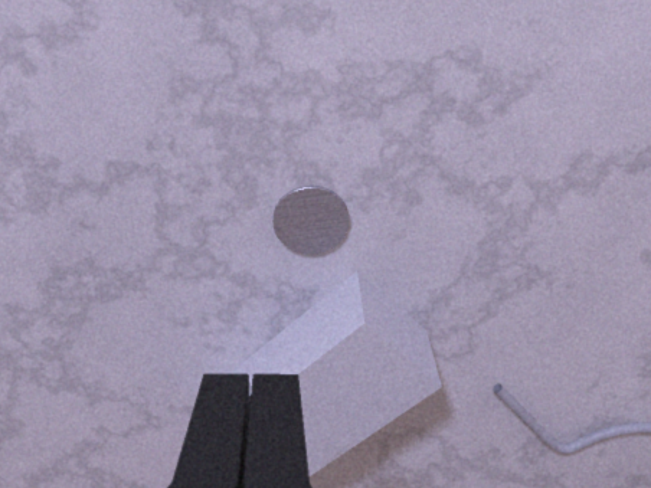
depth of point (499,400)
~0.268 metres

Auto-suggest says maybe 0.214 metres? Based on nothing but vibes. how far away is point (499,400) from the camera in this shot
~0.268 metres

